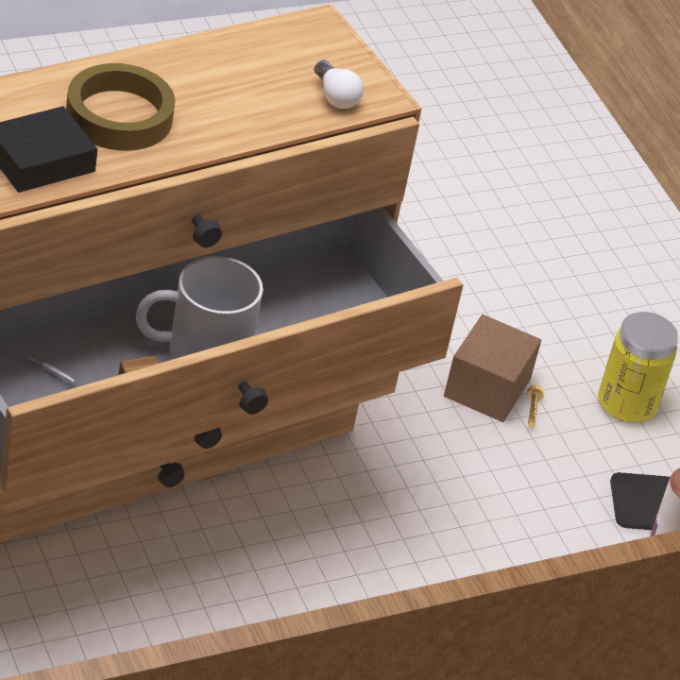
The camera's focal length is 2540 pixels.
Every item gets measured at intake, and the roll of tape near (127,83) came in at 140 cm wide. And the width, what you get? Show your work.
140 cm can't be right, so I'll go by the picture.
Depth ≈ 233.6 cm
Edges: (67, 100), (173, 114)
Span in pixels = √((173 − 67)² + (114 − 100)²) = 107 px
Real span = depth × span in pixels / focal length = 233.6 × 107 / 2540 = 9.8 cm
